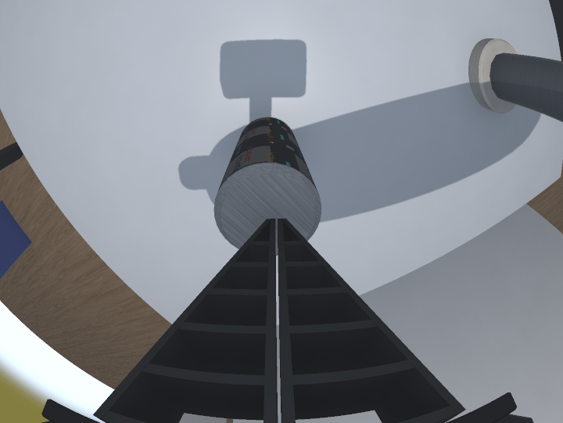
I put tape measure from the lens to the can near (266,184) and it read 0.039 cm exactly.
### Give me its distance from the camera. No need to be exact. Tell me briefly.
I think there's been a mix-up: it looks like 11 cm, not 0.039 cm.

